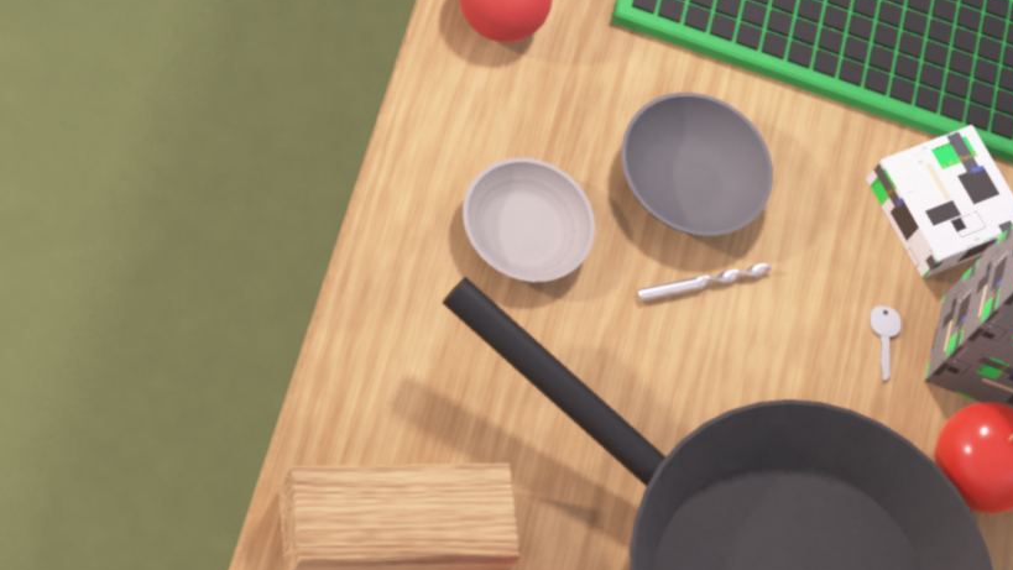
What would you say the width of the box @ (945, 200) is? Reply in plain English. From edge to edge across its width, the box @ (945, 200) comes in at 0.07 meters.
You said it's 0.07 meters.
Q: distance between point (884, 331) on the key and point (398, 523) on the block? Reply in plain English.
0.32 meters
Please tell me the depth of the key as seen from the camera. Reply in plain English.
The camera is 1.62 meters from the key.
